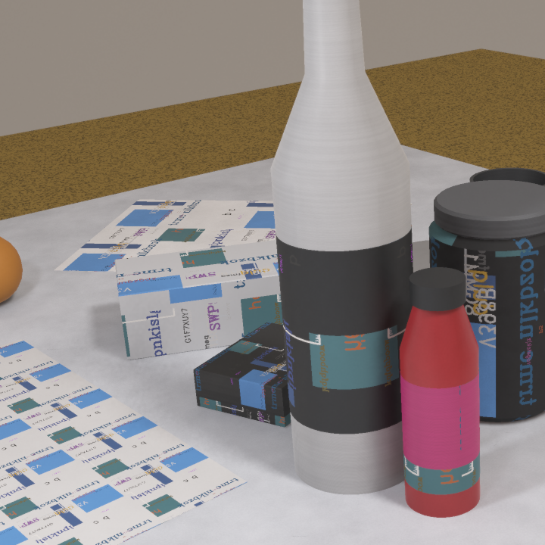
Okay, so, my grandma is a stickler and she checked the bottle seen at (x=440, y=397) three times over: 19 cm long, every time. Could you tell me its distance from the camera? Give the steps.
Actual size = 19.0 cm (as stated)
Endpoints: (438, 267), (441, 517)
Apparent size = √((441 − 438)² + (517 − 267)²) = 250 px
Focal length ≈ 1090 px
Depth = focal length × actual size / apparent size = 1090 × 19.0 / 250 = 82.8 cm
